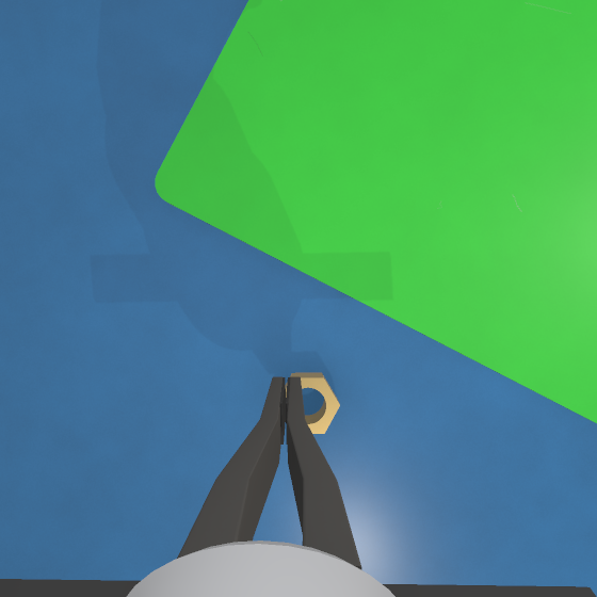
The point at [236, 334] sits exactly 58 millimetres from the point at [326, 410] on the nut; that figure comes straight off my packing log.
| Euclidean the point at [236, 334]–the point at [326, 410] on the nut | 58 millimetres |
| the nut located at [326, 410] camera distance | 165 millimetres |
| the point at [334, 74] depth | 181 millimetres |
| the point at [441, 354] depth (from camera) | 180 millimetres |
